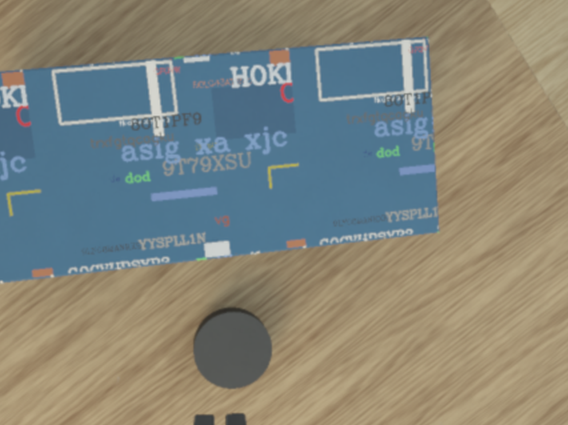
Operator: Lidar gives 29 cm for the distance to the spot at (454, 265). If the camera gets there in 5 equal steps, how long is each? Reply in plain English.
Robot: That comes to 5.8 cm.
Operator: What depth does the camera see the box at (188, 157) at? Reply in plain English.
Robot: The box at (188, 157) is at a depth of 19.4 cm.
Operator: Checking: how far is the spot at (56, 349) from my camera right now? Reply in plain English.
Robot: The spot at (56, 349) has a depth from the camera of 25.3 cm.
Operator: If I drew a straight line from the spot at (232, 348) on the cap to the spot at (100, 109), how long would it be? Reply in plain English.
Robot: The distance from the spot at (232, 348) on the cap to the spot at (100, 109) is 13.1 cm.
